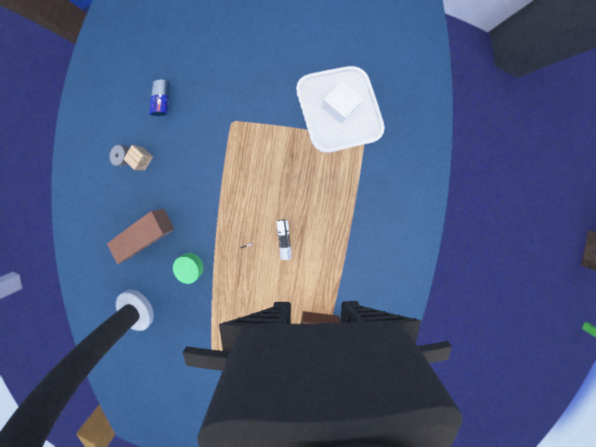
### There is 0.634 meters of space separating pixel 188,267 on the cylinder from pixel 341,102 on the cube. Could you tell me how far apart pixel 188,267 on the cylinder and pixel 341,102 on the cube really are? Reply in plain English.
I get 0.634 meters.

